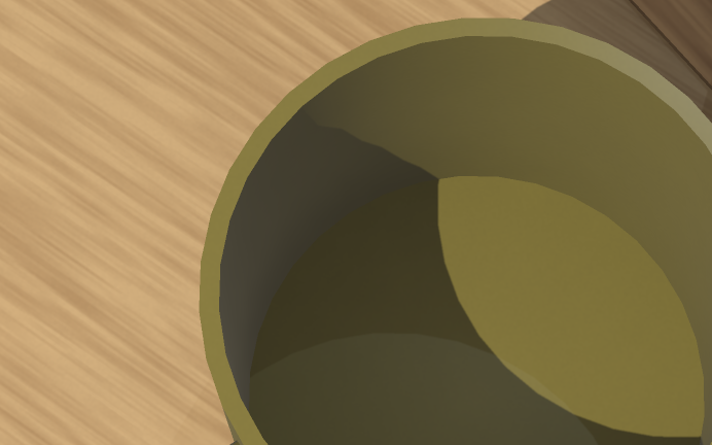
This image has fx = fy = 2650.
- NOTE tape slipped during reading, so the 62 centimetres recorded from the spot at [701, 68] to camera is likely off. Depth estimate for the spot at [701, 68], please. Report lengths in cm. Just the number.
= 48.7
